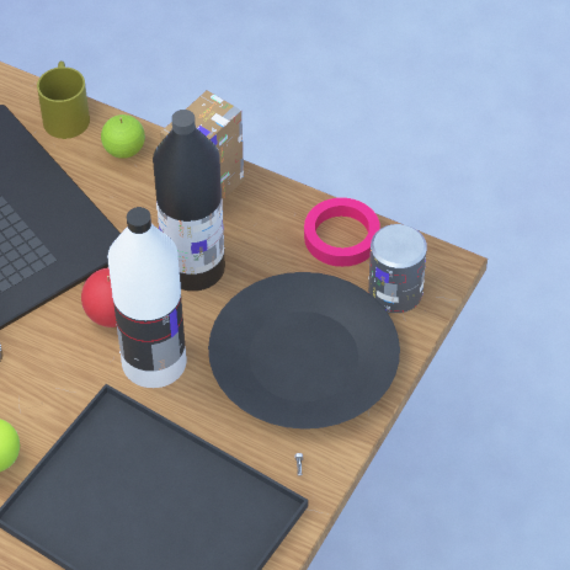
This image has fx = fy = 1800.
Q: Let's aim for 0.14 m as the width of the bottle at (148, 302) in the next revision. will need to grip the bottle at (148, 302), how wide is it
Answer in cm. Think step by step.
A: Distance ≈ 228.2 cm
Endpoints: (114, 300), (180, 294)
Size in the image = √((180 - 114)² + (300 - 294)²) = 66 px
Real size = distance × size in the image / focal length = 228.2 × 66 / 1800 = 8.4 cm
